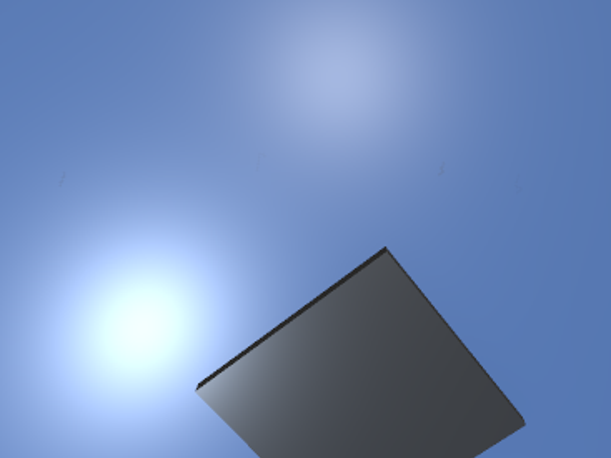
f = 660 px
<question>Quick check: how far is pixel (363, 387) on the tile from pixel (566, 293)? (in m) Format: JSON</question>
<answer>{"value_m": 0.044}</answer>
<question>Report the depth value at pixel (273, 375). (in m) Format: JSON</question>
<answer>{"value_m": 0.131}</answer>
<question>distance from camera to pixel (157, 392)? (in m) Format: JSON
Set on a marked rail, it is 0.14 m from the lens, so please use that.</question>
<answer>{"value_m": 0.14}</answer>
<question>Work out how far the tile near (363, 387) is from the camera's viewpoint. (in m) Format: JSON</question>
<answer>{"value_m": 0.134}</answer>
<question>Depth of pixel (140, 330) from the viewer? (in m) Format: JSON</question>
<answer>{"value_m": 0.136}</answer>
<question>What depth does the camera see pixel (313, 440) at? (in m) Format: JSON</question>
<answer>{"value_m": 0.138}</answer>
